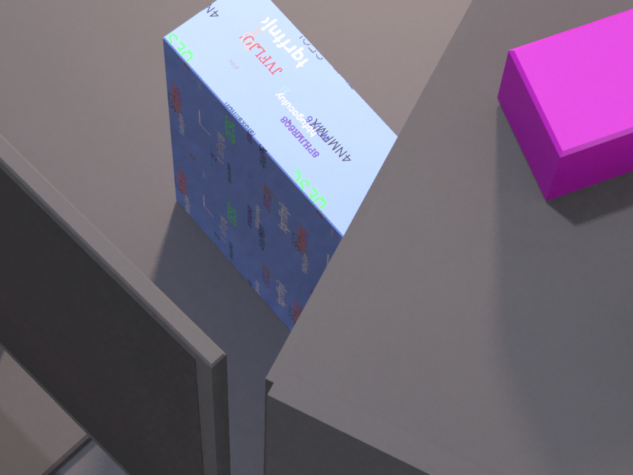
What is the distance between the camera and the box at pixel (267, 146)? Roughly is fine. 1.06 m.
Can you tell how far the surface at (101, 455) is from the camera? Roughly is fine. 1.21 m.
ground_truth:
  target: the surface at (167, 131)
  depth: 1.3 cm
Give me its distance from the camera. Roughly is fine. I think there's been a mix-up: it looks like 1.3 m, not 1.3 cm.
